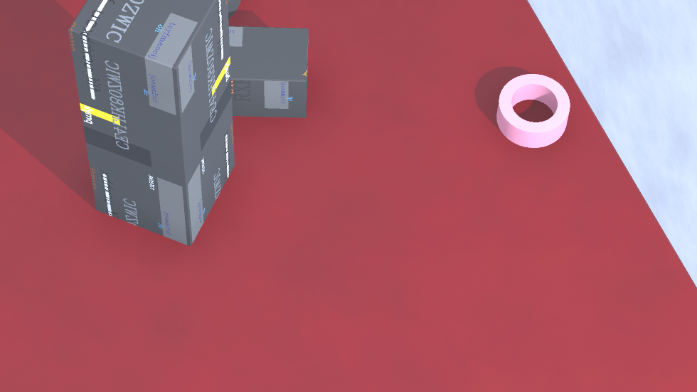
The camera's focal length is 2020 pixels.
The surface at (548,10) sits 1.8 m from the camera.
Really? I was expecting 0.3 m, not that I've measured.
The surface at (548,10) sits 1.8 m from the camera.
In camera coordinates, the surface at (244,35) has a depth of 1.4 m.
